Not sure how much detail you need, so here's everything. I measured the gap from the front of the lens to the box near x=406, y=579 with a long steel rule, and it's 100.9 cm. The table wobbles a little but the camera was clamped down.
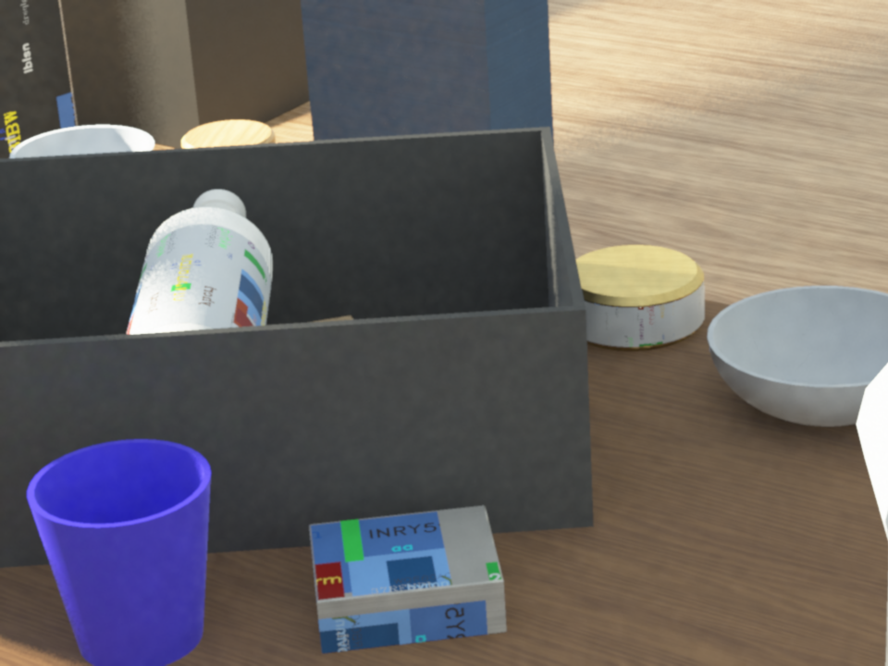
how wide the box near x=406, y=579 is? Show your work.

Depth: about 100.9 cm (as stated)
Endpoints: (315, 589), (499, 568)
Size in the image = sqrt((499 - 315)^2 + (589 - 568)^2) = 185 px
Focal length: about 2200 px
True size = depth * size in the image / focal length = 100.9 * 185 / 2200 = 8.5 cm
